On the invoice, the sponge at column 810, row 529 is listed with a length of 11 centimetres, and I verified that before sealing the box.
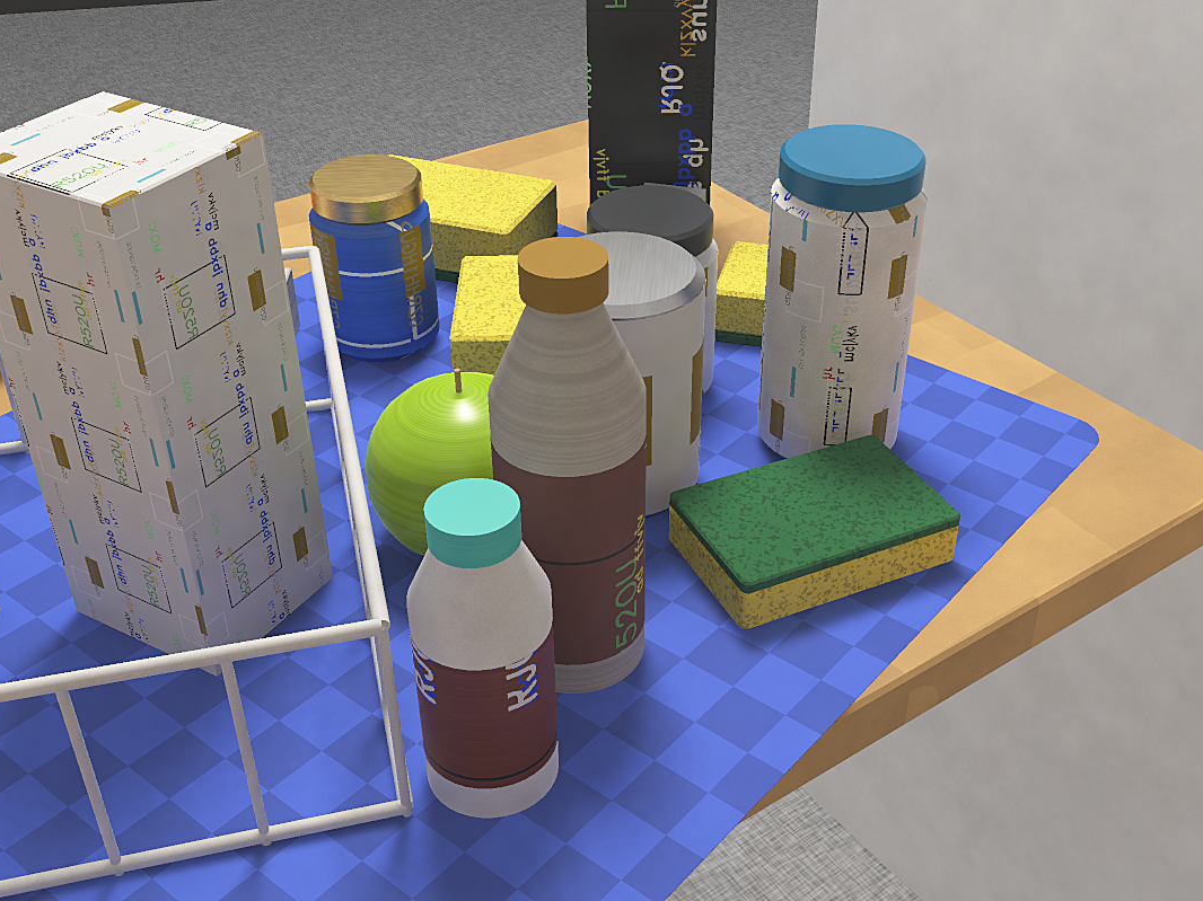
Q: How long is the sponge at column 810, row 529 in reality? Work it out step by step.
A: Physical size = 11.0 cm, as given
Answer: 11.0 cm
